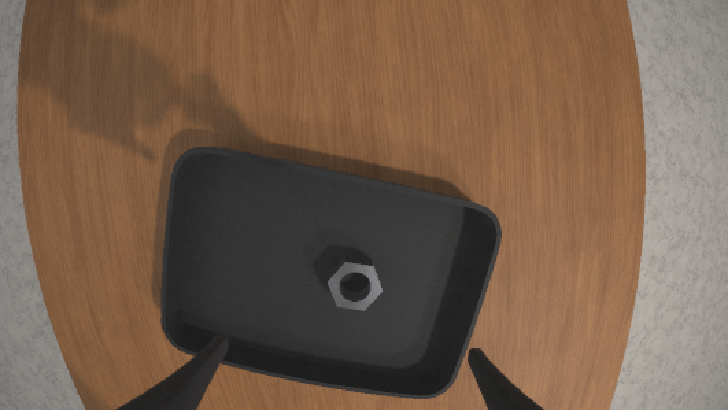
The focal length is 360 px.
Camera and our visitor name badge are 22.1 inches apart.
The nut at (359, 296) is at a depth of 9.5 inches.
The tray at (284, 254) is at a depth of 9.7 inches.
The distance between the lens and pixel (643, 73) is 37.1 inches.
